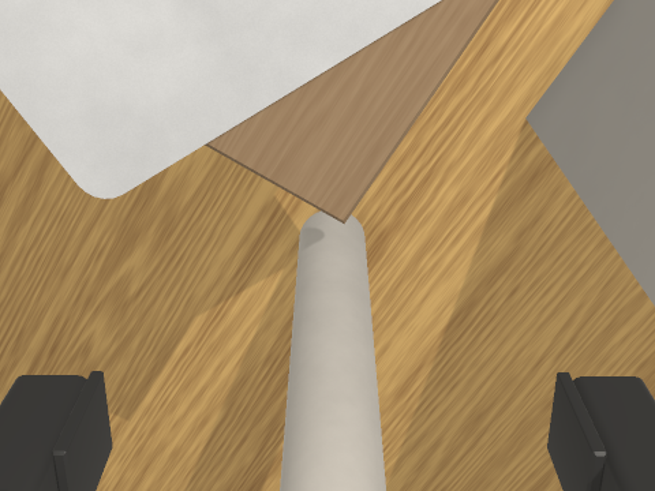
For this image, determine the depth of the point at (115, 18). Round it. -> Approximately 34 cm.
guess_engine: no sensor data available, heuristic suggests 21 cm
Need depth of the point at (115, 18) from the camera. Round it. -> Approximately 34 cm.
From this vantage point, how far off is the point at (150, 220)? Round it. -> Approximately 114 cm.
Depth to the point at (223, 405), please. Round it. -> Approximately 127 cm.
